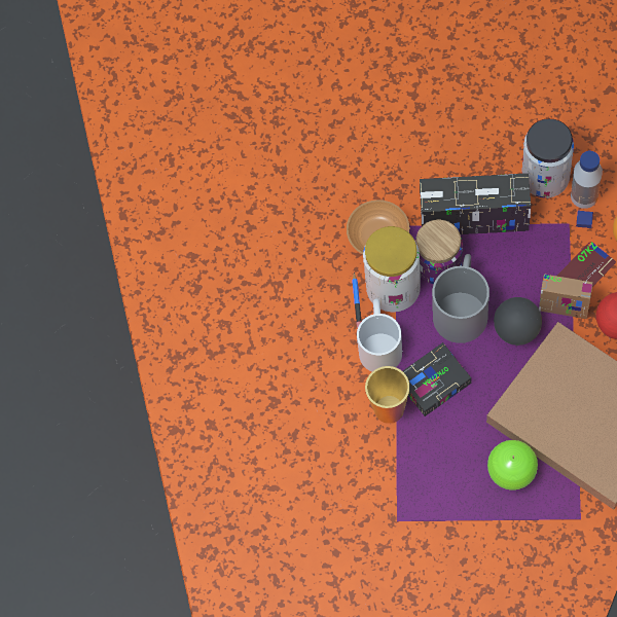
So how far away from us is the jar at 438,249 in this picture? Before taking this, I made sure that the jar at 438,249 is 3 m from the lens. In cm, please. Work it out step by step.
Distance from the camera = 300.0 cm (from the question)
Answer: 300.0 cm
